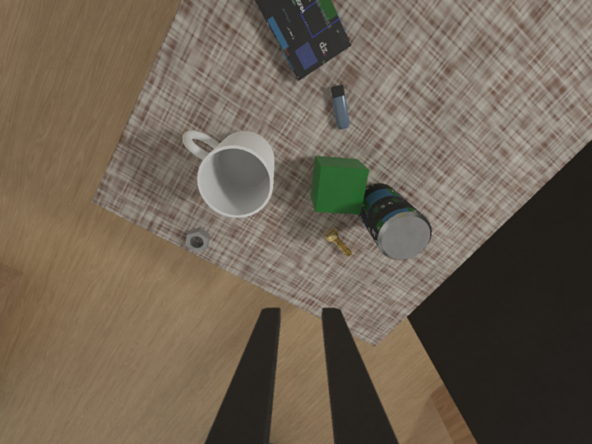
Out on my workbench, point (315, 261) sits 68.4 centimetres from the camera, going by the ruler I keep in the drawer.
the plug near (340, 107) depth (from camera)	52.7 centimetres
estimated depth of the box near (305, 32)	47 centimetres
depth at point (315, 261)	68.4 centimetres
